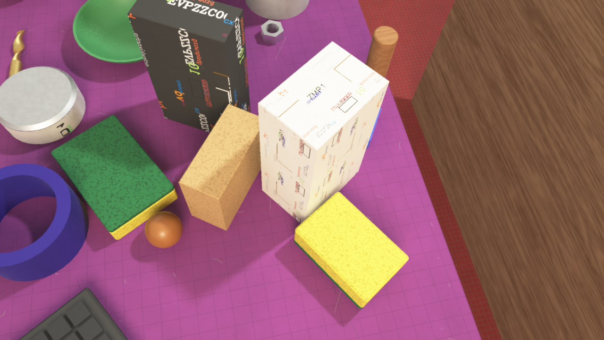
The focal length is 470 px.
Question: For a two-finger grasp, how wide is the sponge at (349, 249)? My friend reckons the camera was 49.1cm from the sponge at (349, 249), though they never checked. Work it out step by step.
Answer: Depth ≈ 45.1 cm
Endpoints: (324, 273), (372, 223)
Size in pixels = sqrt((372 - 324)^2 + (273 - 223)^2) = 69 px
True size = depth * size in pixels / focal length = 45.1 * 69 / 470 = 6.6 cm
